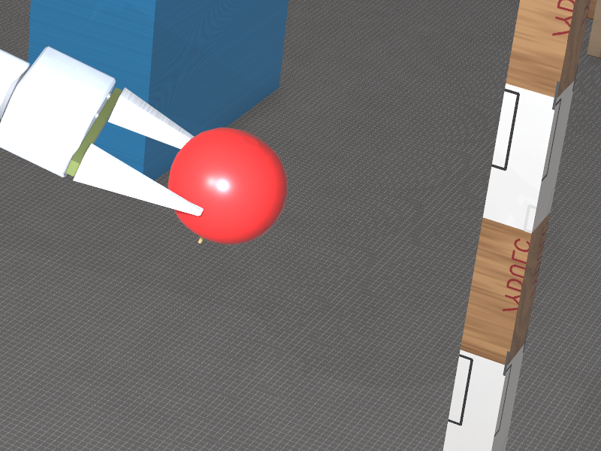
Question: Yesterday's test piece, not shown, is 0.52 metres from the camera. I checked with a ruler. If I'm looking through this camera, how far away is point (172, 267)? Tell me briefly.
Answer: The depth is 3.01 metres.

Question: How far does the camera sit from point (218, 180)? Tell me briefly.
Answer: Its depth is about 1.22 metres.

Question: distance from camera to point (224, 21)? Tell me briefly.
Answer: About 3.3 metres from the camera.

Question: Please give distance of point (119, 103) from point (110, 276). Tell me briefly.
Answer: I'd say 1.69 metres.

